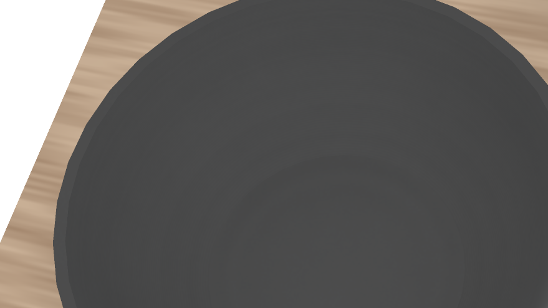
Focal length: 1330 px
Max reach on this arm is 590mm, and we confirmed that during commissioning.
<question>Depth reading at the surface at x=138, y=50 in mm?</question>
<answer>385mm</answer>
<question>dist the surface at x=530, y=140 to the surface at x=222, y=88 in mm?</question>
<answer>81mm</answer>
